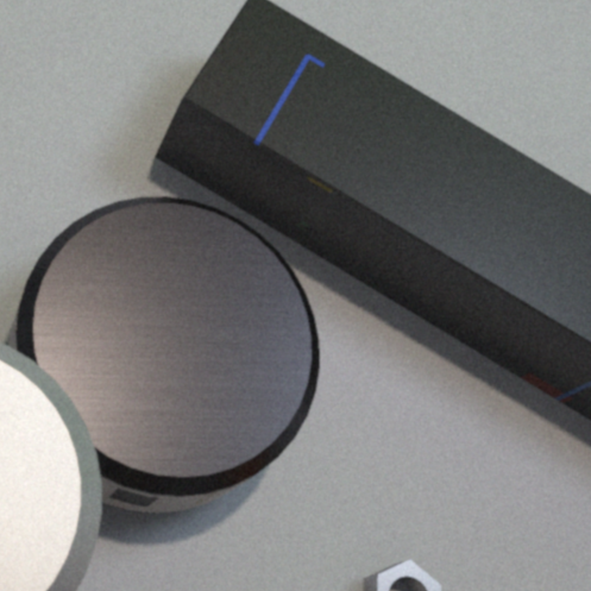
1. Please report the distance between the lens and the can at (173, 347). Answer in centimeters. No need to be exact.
28cm
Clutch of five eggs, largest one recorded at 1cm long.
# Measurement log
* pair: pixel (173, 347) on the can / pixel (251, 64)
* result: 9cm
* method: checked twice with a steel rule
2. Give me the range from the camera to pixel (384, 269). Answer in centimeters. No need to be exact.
32cm
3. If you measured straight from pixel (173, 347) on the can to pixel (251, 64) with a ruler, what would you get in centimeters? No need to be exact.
9cm
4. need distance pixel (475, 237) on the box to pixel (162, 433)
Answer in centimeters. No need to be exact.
11cm
